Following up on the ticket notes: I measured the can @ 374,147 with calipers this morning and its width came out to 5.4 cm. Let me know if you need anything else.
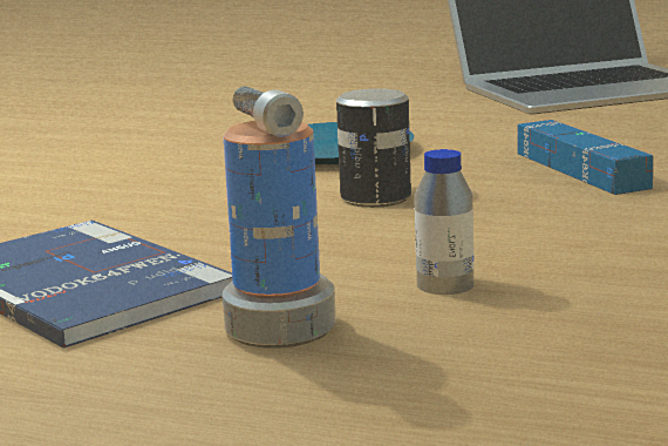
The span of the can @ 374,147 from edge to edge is 5.4 cm.
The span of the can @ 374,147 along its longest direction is 9 cm.
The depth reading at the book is 76.4 cm.
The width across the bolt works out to 2.1 cm.
